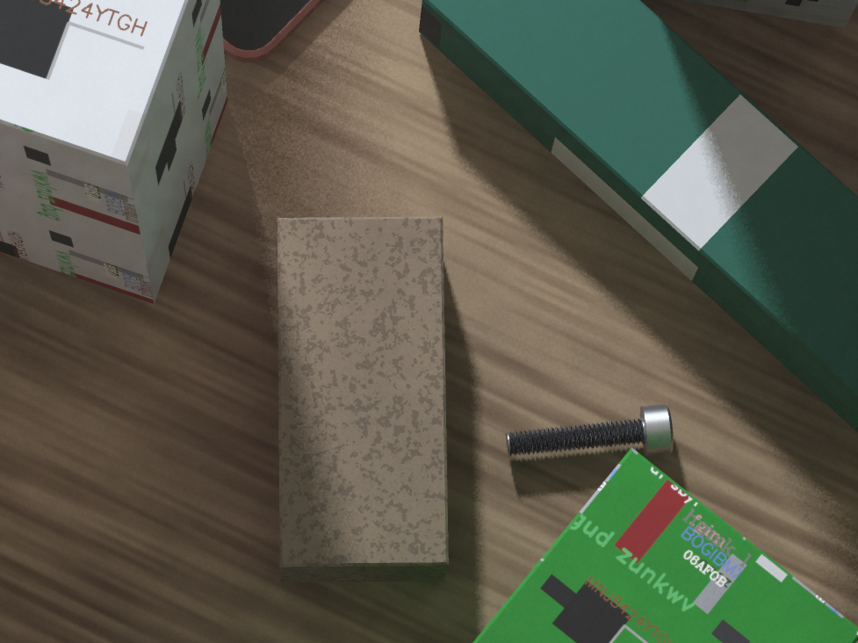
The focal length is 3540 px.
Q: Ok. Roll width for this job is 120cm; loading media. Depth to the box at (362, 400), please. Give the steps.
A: Physical size: about 10.8 cm
Edges: (361, 217), (364, 580)
Apparent size = sqrt((364 - 361)^2 + (580 - 217)^2) = 363 px
Distance from the camera = focal length * physical size / apparent size = 3540 * 10.8 / 363 = 105.3 cm
